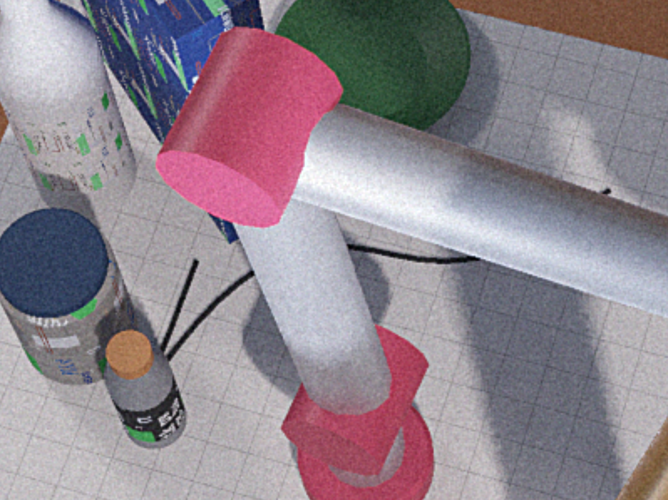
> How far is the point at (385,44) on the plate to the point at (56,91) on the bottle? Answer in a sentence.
It comes to 0.3 metres.
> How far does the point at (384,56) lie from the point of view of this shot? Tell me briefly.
Looks like 1.8 metres.
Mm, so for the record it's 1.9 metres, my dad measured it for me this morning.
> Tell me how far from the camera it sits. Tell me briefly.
According to the information above, 1.9 metres.
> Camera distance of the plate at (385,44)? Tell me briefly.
1.9 metres.
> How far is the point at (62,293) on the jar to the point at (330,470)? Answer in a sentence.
It comes to 0.2 metres.
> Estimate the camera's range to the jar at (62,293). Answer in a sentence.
The depth is 1.7 metres.
